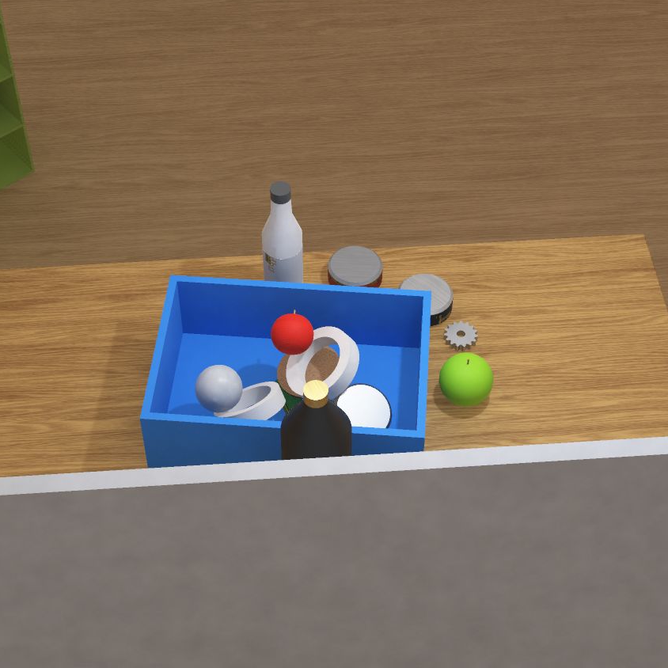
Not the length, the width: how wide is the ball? 0.07 m
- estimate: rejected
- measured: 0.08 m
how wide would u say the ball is 0.08 m
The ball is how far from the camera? 2.39 m
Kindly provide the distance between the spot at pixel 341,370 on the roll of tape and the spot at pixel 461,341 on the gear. 0.3 m
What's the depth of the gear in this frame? 2.6 m
